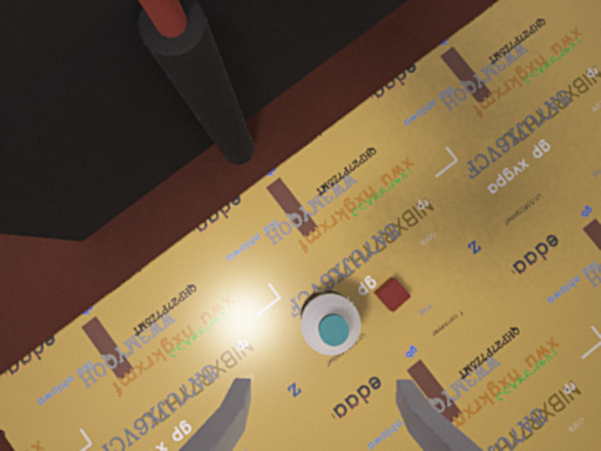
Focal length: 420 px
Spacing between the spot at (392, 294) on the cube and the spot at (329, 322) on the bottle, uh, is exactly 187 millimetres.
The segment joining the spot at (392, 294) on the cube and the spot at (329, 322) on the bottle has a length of 187 millimetres.
